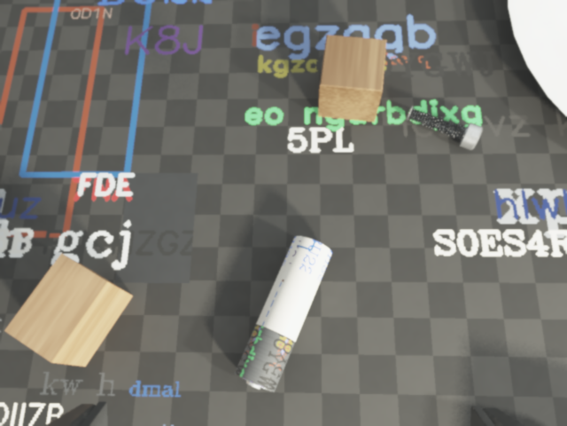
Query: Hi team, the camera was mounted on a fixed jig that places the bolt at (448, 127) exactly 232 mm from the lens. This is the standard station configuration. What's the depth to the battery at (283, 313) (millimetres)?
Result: 198
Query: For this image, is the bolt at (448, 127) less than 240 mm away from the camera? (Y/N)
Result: Y
